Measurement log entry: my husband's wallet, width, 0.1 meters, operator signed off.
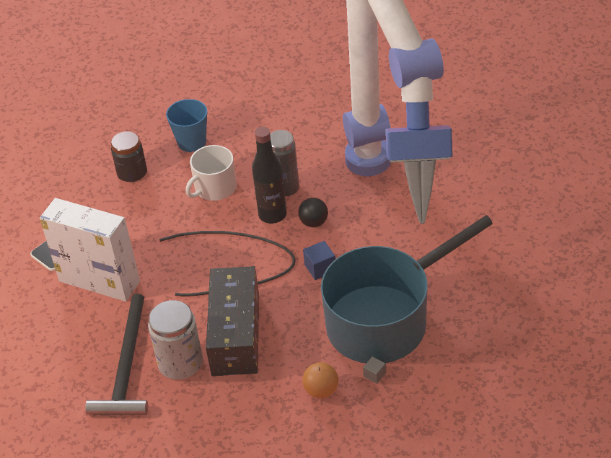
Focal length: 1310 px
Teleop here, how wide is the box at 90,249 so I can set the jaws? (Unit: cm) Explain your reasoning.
Distance from the camera ≈ 256.3 cm
Edges: (45, 235), (134, 262)
Apparent size = √((134 - 45)² + (262 - 235)²) = 93 px
Real size = distance from the camera · apparent size / focal length = 256.3 · 93 / 1310 = 18.2 cm
